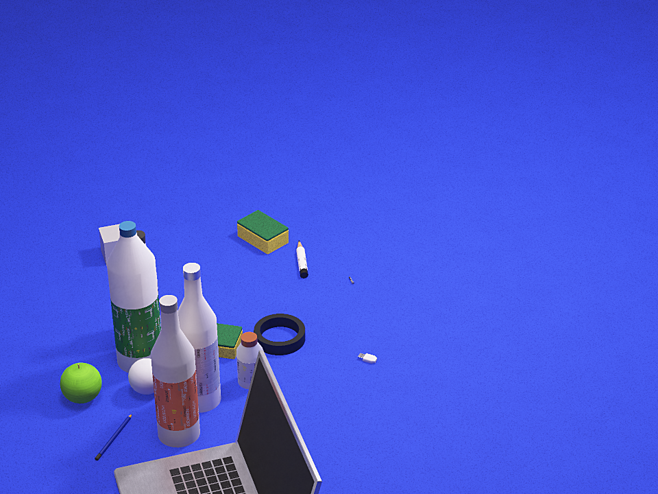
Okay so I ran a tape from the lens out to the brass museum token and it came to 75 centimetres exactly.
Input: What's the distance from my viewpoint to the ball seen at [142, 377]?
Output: 276 centimetres.
